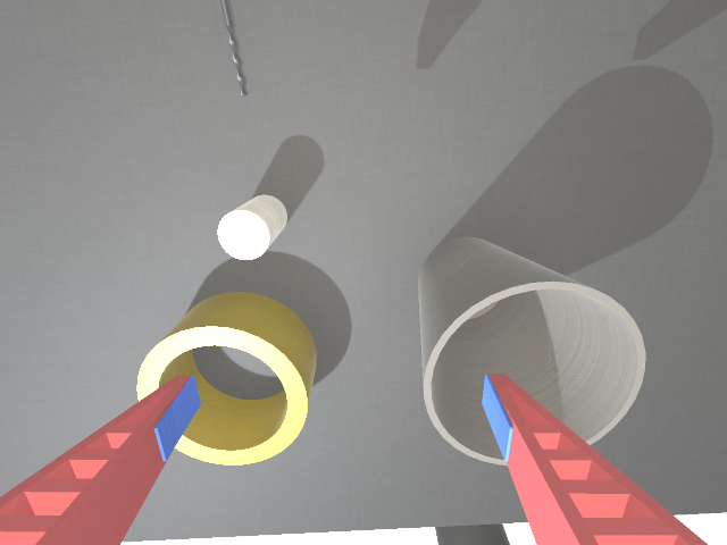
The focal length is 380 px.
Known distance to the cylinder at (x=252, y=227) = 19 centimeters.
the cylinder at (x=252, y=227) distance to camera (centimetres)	19
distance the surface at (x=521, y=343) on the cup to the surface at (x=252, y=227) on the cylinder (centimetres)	16.3
